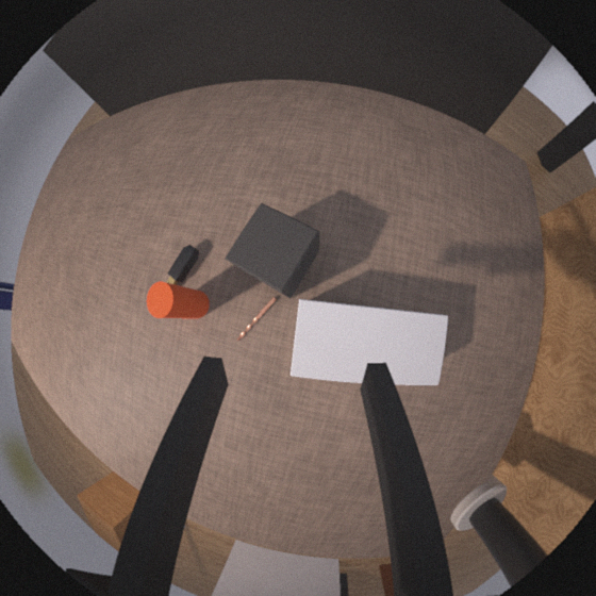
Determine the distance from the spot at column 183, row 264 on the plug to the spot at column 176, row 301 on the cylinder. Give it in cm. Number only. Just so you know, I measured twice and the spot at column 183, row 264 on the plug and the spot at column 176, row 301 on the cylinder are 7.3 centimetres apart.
7.3
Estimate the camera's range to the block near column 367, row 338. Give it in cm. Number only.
17.3
